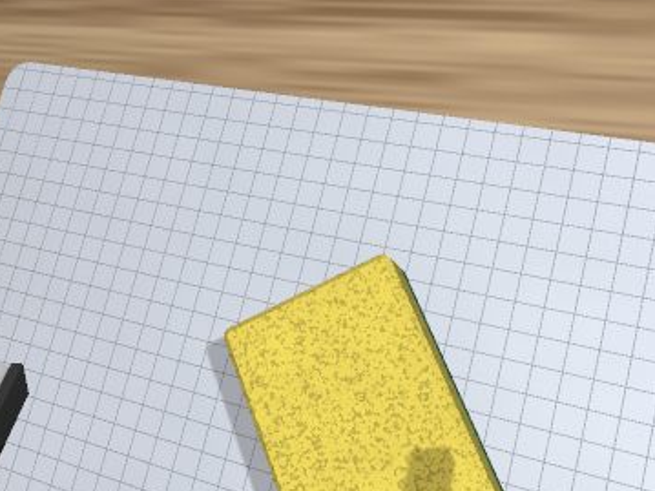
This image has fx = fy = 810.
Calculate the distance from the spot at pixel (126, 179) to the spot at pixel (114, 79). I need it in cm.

approx 4.4cm

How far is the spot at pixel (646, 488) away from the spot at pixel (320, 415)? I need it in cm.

About 9.4cm, straight-line.

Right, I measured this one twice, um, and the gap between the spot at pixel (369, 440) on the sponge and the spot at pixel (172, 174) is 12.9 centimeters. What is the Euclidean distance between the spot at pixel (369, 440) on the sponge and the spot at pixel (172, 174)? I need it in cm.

According to the information above, 12.9cm.

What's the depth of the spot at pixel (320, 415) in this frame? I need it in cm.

The camera is 24cm from the spot at pixel (320, 415).

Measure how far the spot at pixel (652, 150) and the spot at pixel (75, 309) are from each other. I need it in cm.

It comes to 20.8cm.

